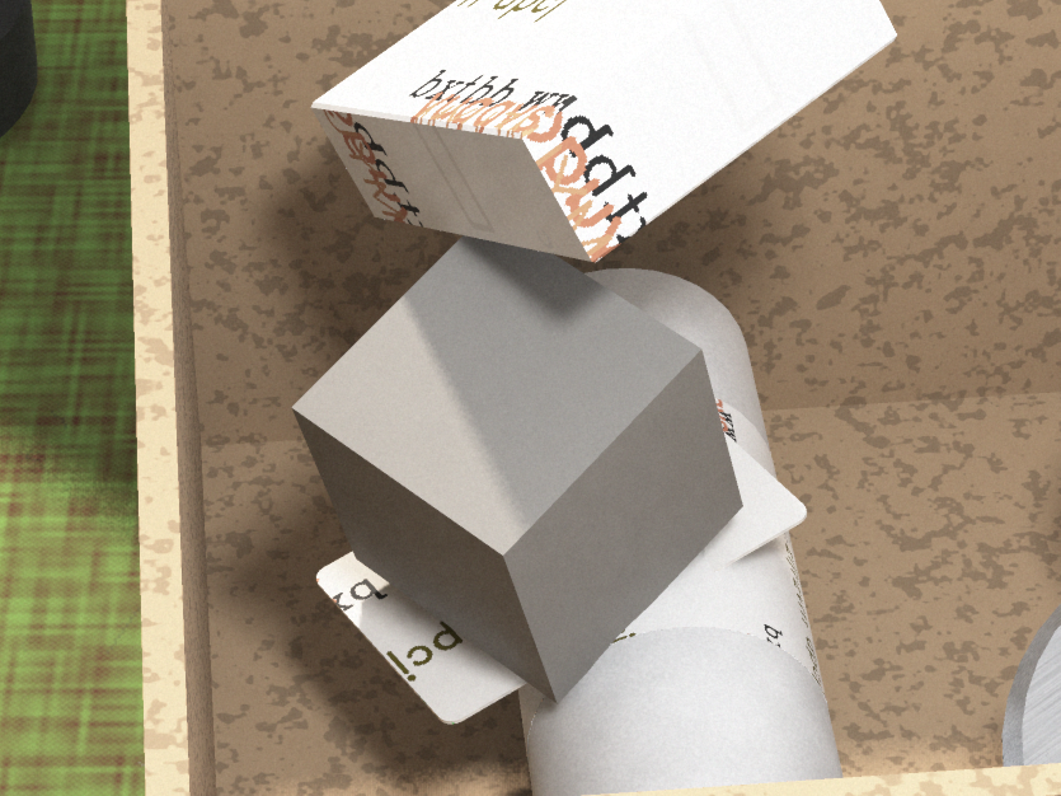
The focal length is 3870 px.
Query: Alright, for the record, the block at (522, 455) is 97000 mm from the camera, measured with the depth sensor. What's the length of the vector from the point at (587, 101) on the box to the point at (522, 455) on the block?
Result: 69 mm
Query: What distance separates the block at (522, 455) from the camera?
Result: 97000 mm can't be right. It looks like about 708 mm.
